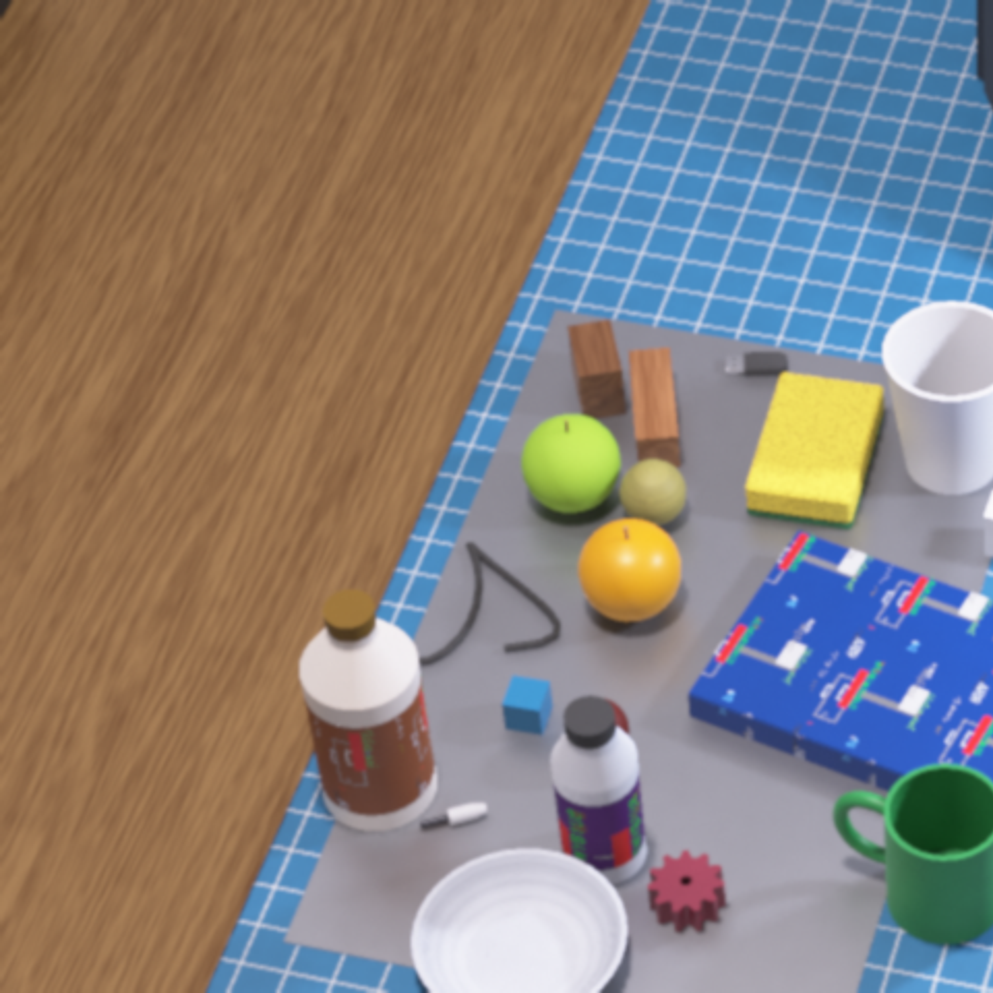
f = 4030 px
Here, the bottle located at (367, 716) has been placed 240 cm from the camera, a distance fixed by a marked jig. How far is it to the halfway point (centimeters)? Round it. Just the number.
120

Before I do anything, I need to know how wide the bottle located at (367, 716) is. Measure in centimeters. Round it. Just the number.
7

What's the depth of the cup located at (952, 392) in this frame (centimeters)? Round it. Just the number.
268

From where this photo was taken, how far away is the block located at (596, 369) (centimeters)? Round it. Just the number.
268

